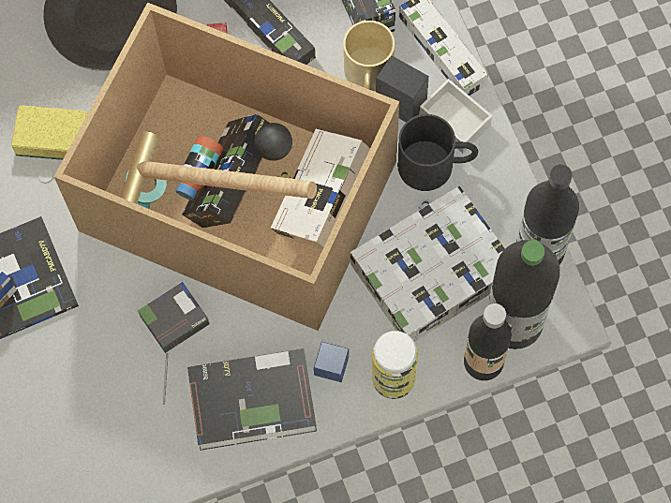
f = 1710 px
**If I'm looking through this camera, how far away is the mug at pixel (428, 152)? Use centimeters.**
265

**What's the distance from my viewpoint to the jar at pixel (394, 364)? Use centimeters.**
238

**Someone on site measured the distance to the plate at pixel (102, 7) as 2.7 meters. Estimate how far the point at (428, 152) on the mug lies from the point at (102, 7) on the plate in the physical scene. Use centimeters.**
57

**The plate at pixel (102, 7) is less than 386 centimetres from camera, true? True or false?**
True

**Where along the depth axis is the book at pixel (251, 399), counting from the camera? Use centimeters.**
245

